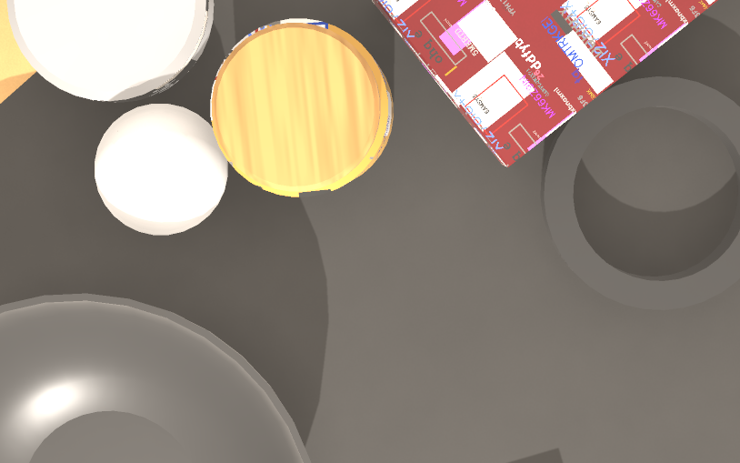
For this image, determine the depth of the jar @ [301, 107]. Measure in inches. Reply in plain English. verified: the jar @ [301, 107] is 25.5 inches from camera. The distance from the camera to the jar @ [301, 107] is 25.5 inches.
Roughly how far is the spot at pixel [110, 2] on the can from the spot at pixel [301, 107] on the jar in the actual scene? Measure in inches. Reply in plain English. From the spot at pixel [110, 2] on the can to the spot at pixel [301, 107] on the jar it is 5.2 inches.
